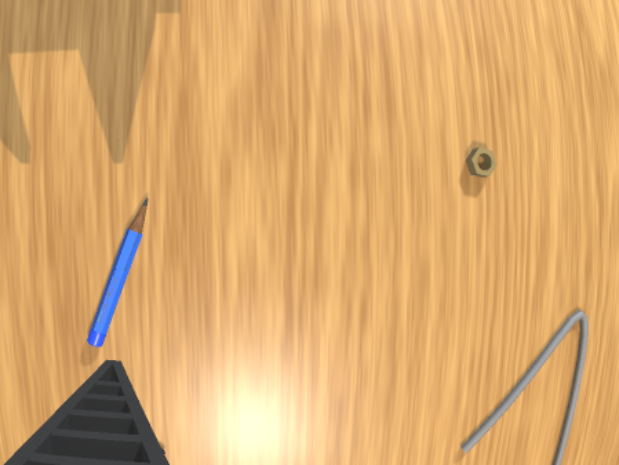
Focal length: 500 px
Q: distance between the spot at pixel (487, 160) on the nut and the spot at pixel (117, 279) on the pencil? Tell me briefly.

About 22.8 centimetres.

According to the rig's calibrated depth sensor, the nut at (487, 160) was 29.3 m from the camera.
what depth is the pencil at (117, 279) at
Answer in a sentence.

I'd estimate 24.9 centimetres.

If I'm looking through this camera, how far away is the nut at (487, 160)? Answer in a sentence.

I think there's been a mix-up: it looks like 29.3 centimetres, not 29.3 m.

